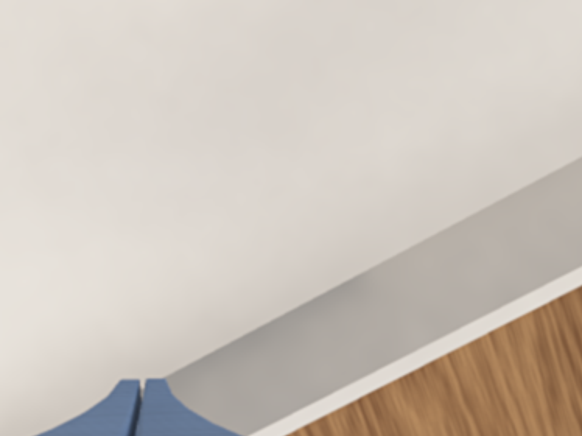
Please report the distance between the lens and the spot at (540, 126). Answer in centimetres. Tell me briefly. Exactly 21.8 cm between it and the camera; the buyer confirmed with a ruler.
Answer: It's 21.8 cm.
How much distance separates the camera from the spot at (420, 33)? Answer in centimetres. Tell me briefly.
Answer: That's 20.6 cm.
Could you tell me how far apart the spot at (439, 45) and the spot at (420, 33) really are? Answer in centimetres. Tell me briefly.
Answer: Straight line: 0.5 cm.
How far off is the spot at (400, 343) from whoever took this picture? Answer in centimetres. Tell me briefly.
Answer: 19.2 cm.
